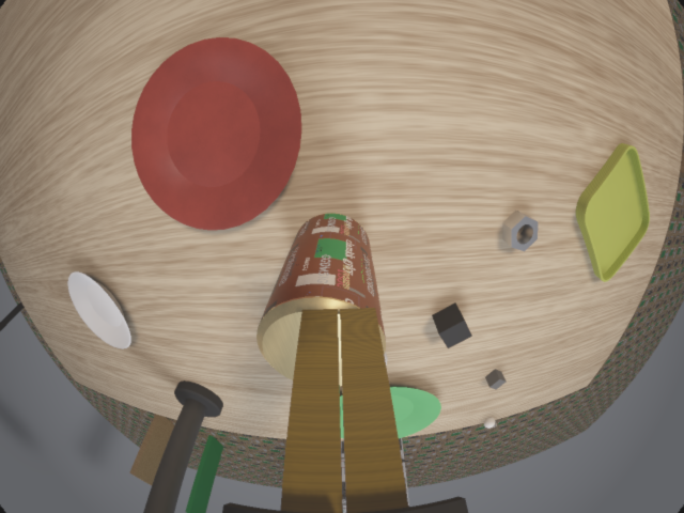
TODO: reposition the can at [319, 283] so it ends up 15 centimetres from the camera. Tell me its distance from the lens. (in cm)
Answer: 12.1 centimetres
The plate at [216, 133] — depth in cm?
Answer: 18 centimetres
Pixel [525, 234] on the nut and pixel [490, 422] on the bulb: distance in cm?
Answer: 39.4 centimetres
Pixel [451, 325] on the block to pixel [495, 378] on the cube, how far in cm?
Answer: 17.2 centimetres
